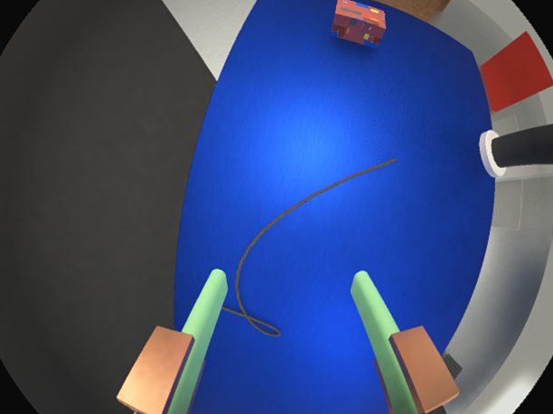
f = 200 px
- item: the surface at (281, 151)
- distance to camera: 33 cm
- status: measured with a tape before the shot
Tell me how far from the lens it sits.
33 cm
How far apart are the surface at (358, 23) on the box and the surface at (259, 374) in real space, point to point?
81.1 cm
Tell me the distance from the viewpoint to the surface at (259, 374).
34.3 cm
